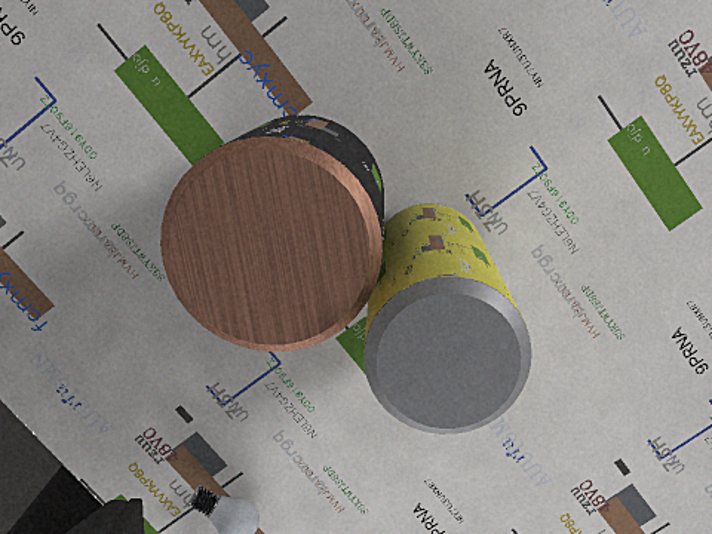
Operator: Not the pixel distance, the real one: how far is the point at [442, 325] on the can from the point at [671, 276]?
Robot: about 181 mm
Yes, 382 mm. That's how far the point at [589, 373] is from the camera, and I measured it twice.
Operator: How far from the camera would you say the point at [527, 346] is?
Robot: about 241 mm
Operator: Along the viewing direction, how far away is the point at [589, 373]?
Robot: 382 mm
